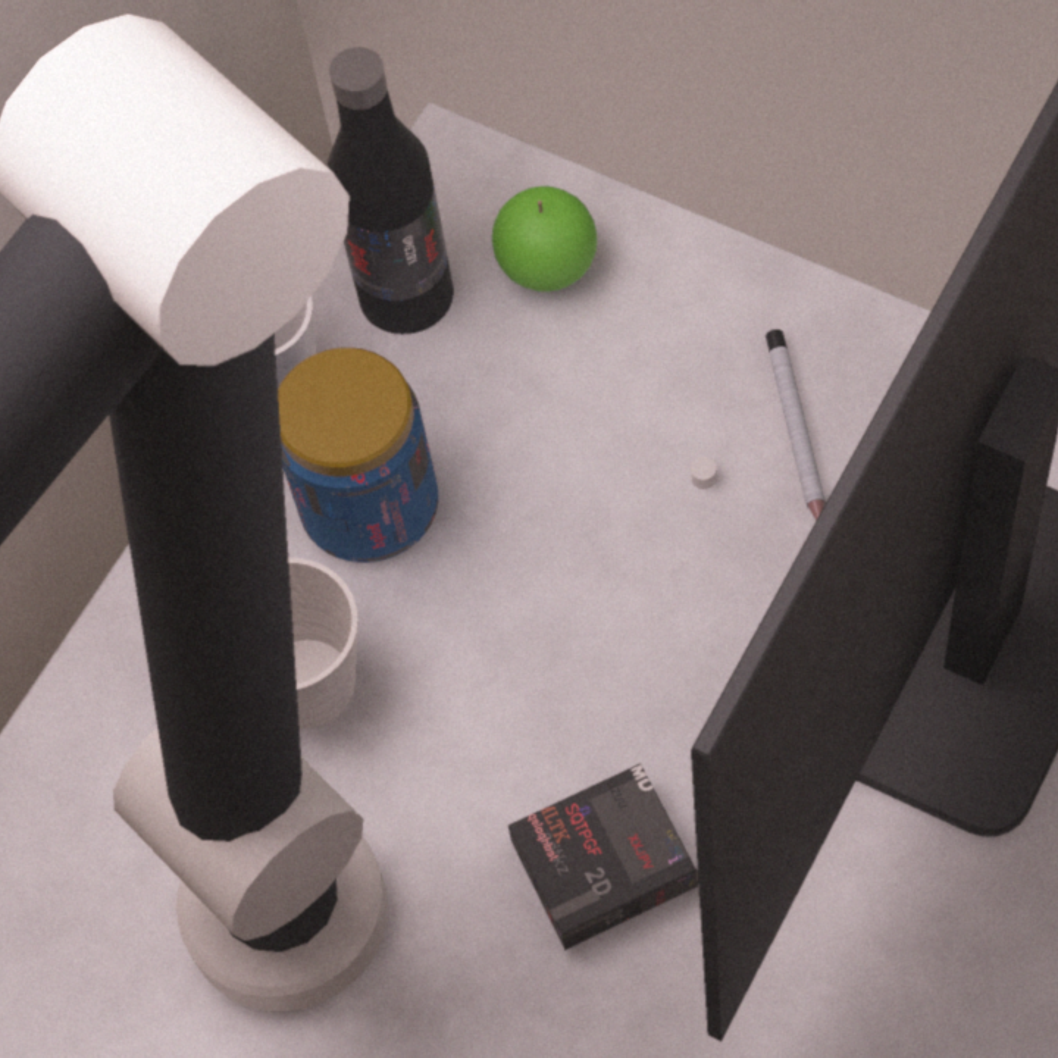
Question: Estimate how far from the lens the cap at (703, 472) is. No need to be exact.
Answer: 1.6m

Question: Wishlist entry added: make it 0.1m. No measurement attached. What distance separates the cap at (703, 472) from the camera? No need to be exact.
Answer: 1.6m

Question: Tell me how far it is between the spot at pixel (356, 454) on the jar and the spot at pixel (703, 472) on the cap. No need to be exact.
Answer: 0.2m

